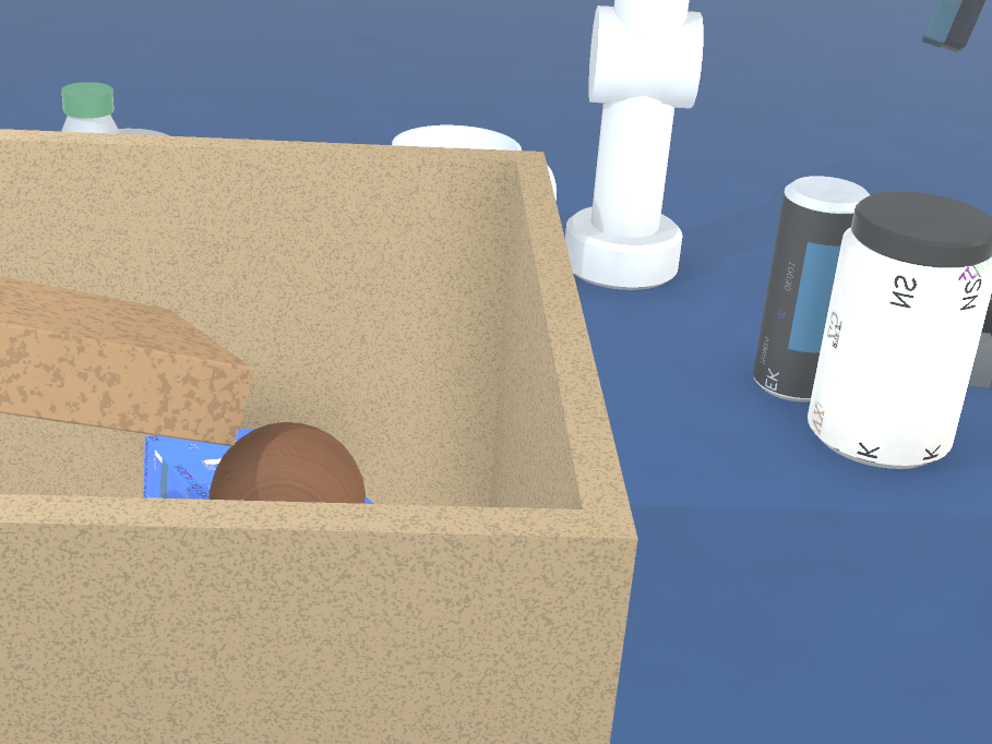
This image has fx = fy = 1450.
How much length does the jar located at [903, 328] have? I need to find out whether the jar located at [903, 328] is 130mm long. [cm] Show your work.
Depth ≈ 83.7 cm
Endpoints: (867, 463), (934, 194)
Span in pixels = √((934 − 867)² + (463 − 194)²) = 277 px
Actual span = depth × span in pixels / focal length = 83.7 × 277 / 1450 = 16.0 cm
